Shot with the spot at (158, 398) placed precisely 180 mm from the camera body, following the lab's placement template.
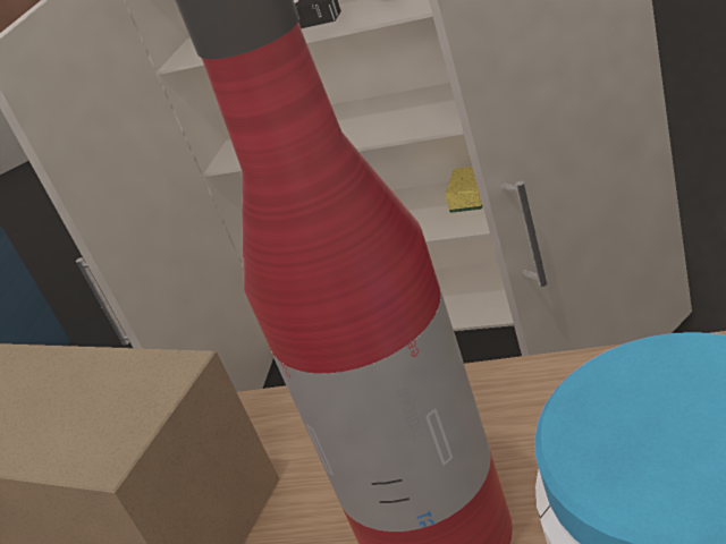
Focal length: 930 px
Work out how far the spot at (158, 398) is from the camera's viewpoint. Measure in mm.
180
